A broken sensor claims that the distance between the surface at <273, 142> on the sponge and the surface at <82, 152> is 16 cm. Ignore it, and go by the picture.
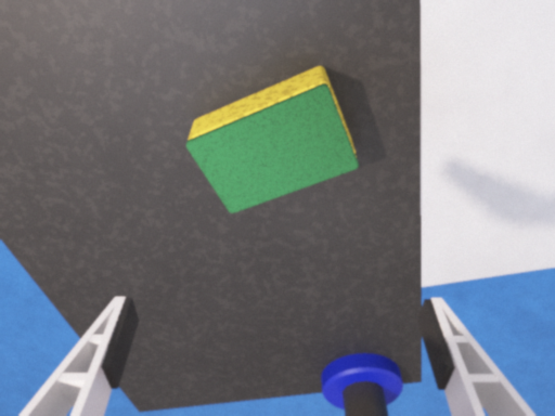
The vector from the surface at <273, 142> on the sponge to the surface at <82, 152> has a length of 15 cm.
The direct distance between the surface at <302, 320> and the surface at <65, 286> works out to 23 cm.
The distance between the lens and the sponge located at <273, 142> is 27 cm.
